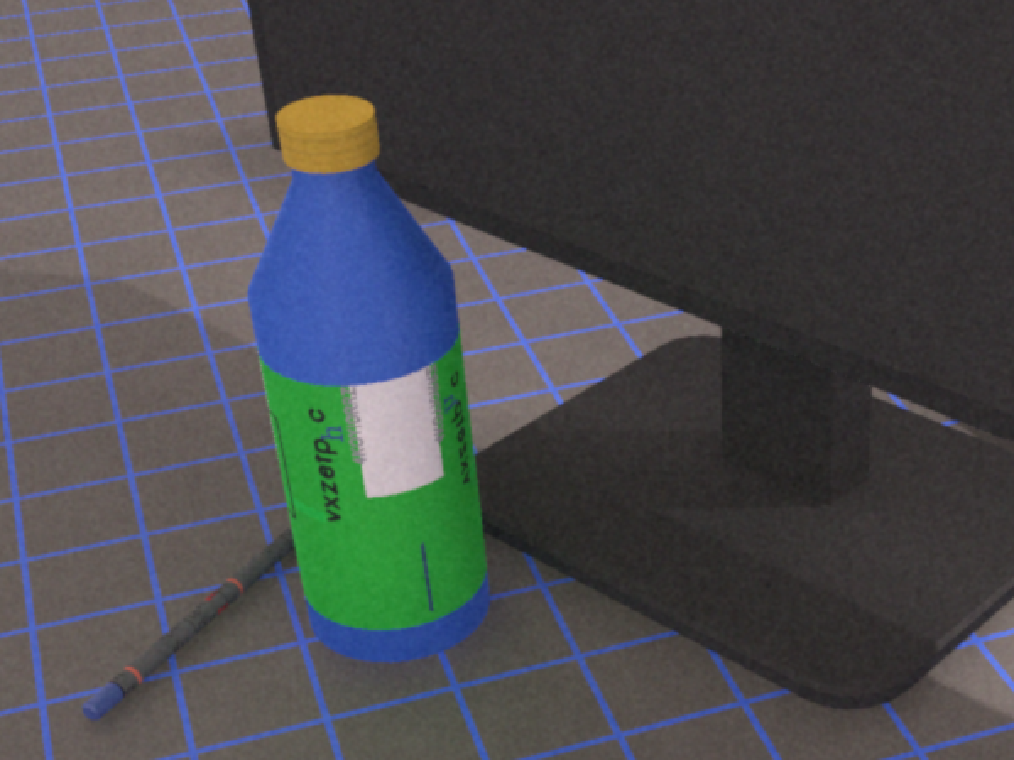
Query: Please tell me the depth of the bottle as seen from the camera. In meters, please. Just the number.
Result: 0.578
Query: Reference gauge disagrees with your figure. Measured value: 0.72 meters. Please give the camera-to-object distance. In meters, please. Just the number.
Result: 0.72
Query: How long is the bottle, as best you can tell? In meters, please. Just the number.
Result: 0.247
